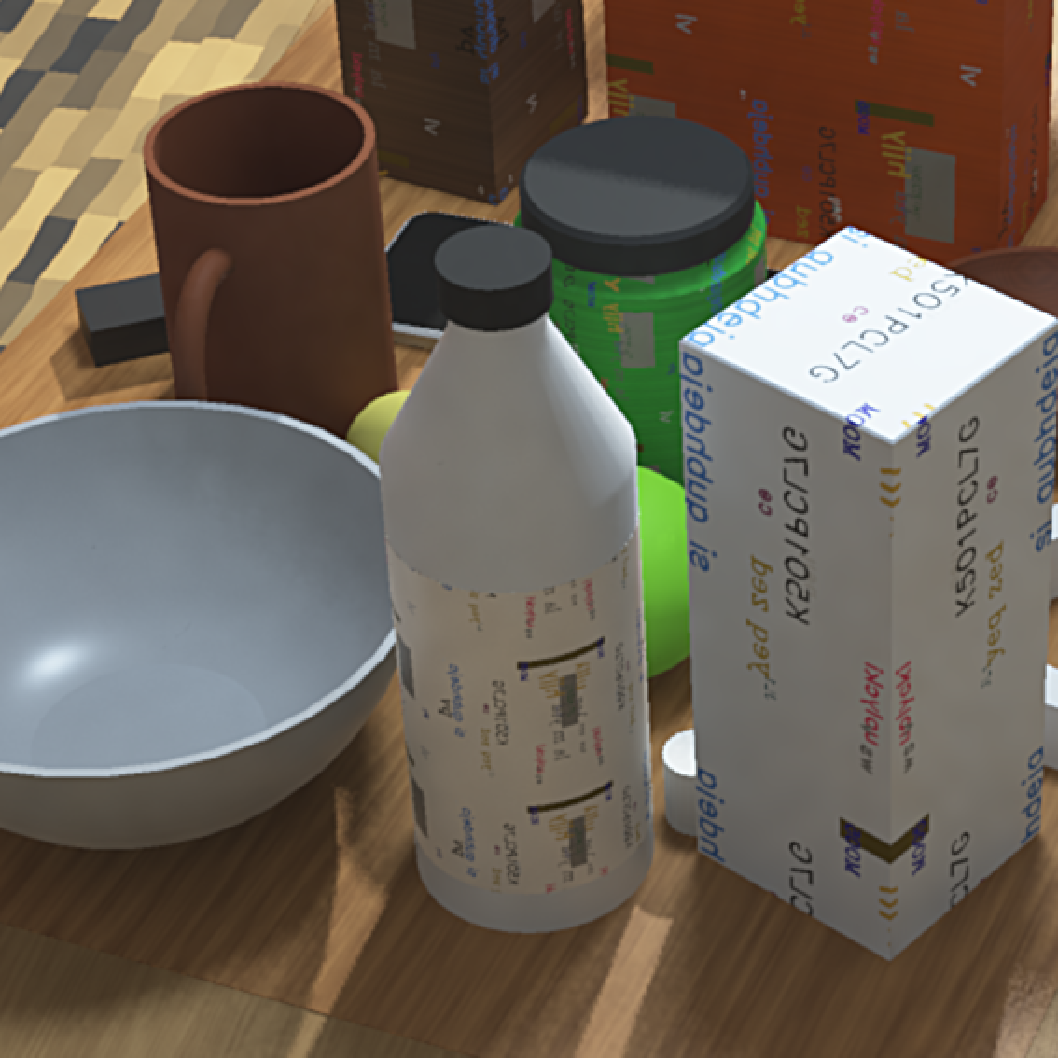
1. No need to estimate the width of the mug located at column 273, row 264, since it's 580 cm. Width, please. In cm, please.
580 cm can't be right. It looks like about 7.1 cm.
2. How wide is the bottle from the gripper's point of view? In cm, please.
Close to 6.7 cm.
